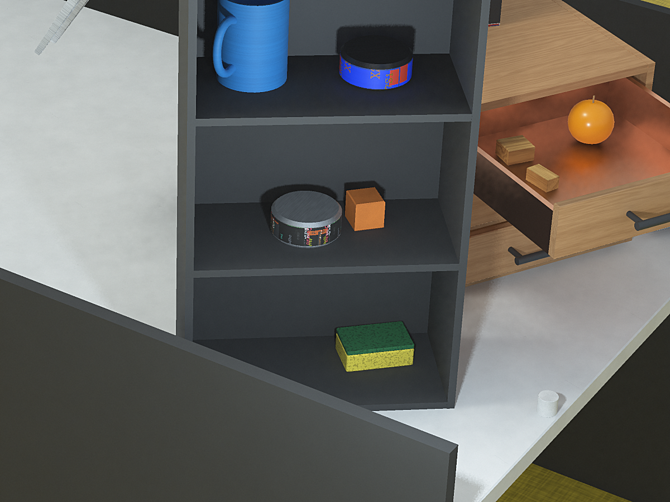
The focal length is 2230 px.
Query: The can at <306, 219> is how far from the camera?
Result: 2.64 m
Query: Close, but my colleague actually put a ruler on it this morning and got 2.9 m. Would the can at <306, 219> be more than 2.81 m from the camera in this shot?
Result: yes
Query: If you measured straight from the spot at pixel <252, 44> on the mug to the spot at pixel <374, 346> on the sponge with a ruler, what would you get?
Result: 0.51 m
